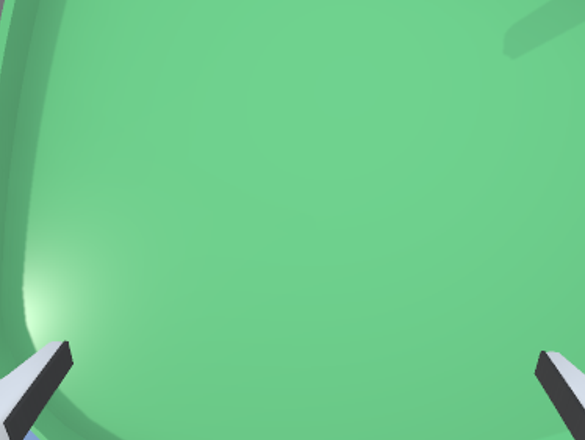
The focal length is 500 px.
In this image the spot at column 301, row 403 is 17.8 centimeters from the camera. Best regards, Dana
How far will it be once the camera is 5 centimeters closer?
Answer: 12.8 centimeters.
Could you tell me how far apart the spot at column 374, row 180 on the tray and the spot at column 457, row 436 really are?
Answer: 10.4 centimeters.
